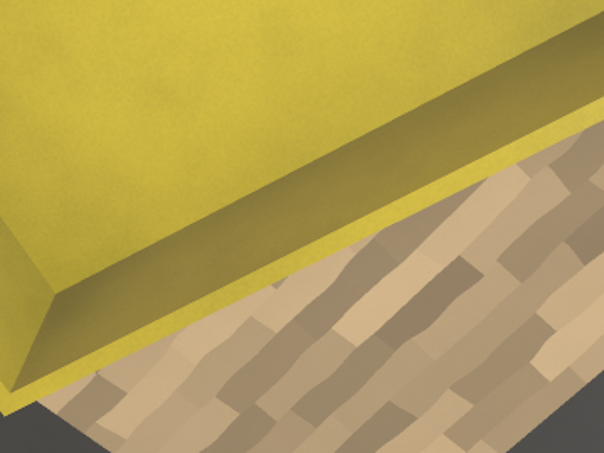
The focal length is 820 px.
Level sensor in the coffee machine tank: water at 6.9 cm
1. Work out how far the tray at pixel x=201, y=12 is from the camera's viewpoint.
The z-distance from the camera to the tray at pixel x=201, y=12 is 18.6 cm.
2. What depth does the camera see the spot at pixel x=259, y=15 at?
The depth of the spot at pixel x=259, y=15 is 18.7 cm.
